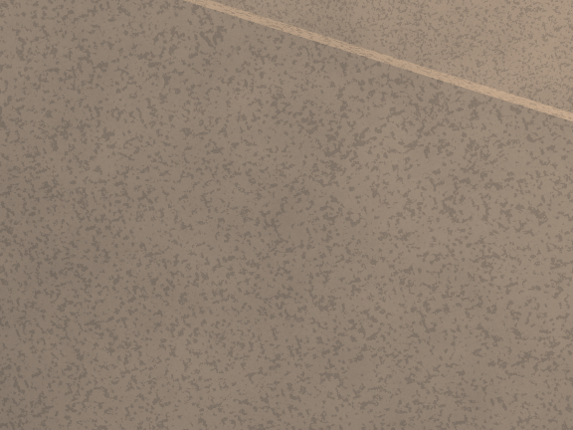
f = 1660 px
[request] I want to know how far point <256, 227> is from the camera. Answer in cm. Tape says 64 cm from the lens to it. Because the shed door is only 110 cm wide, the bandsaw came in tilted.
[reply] 64 cm
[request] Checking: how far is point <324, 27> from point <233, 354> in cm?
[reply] About 45.7 cm
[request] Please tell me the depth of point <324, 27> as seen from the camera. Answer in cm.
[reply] About 107.4 cm
